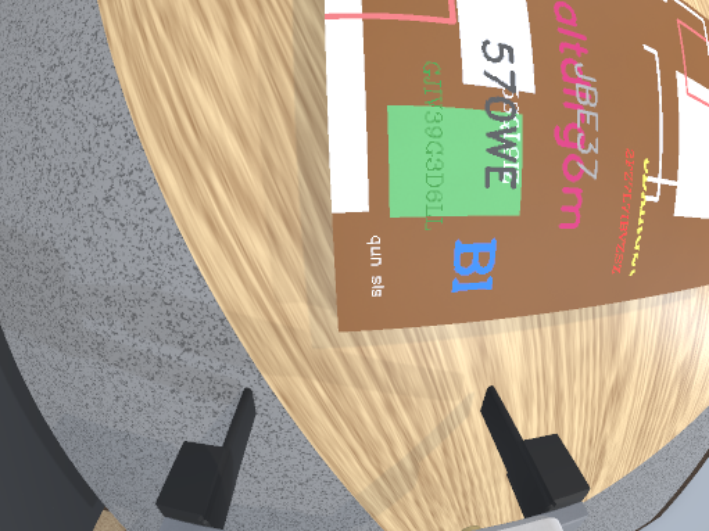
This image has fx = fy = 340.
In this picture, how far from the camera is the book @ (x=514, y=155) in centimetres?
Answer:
approx. 8.4 centimeters
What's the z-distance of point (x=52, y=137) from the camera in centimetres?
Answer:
approx. 8 centimeters
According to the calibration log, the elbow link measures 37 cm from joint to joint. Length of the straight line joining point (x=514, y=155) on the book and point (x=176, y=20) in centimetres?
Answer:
approx. 10.9 centimeters
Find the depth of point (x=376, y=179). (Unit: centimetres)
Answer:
approx. 8.5 centimeters
